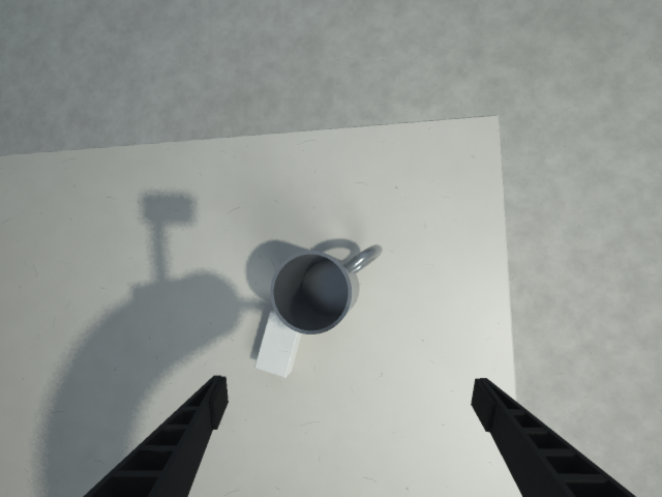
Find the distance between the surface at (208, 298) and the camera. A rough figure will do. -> 39 centimetres
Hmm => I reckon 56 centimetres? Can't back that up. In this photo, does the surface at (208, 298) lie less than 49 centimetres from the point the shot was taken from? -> yes
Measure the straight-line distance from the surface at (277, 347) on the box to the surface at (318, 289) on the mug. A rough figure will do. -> 7 centimetres
